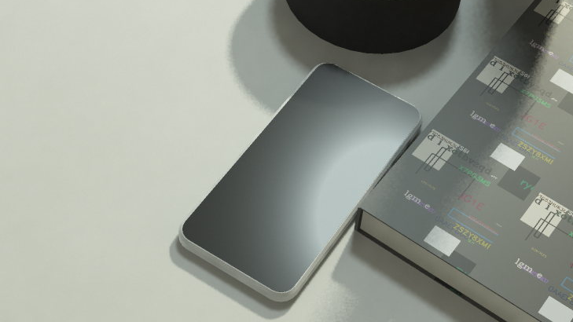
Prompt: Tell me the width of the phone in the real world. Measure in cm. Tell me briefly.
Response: The phone measures 7.3 centimetres across.

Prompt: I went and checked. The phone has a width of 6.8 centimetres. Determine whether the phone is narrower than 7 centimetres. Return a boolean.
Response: true

